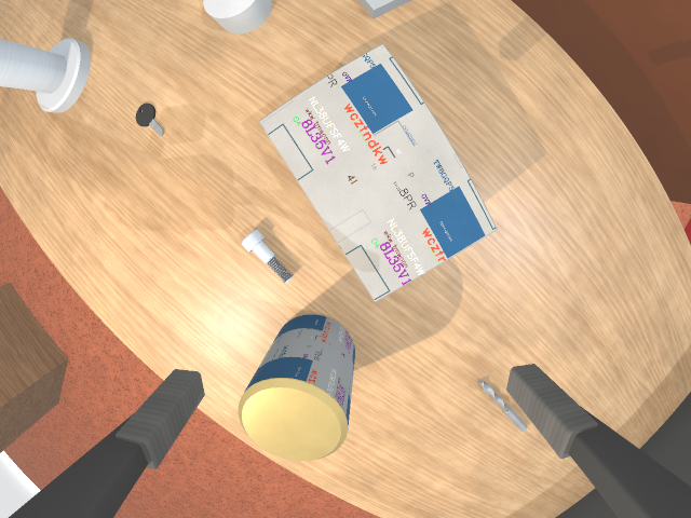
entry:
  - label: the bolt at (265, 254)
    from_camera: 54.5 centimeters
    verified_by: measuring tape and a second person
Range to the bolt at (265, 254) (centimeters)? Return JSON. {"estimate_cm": 54.5}
